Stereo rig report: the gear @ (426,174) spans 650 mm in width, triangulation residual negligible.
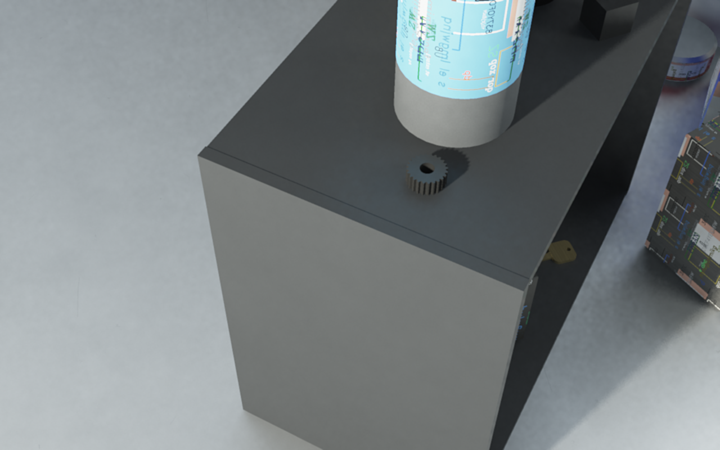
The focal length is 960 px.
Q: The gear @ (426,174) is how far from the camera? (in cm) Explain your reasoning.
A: 650 mm can't be right, so I'll go by the picture.
True size ≈ 2.3 cm
Edges: (406, 172), (446, 176)
Size in the image = √((446 - 406)² + (176 - 172)²) = 40 px
Depth = focal length · true size / size in the image = 960 · 2.3 / 40 = 55.2 cm
